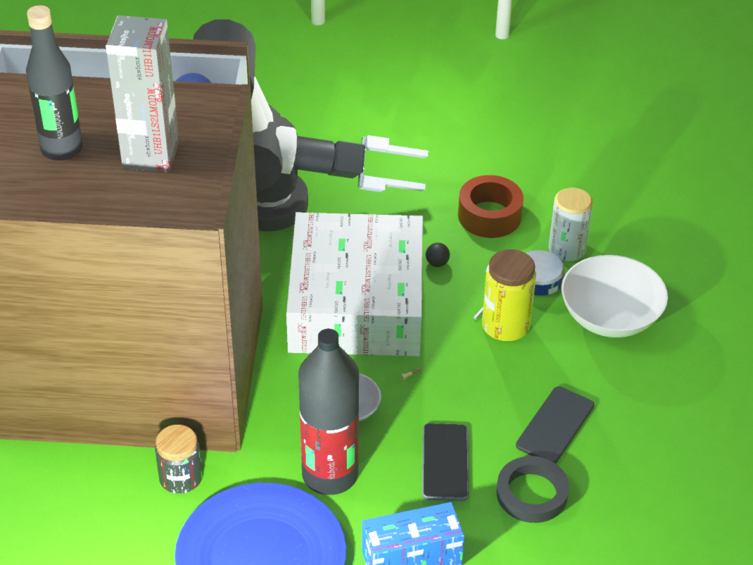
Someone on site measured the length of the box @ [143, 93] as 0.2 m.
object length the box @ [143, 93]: 0.2 m
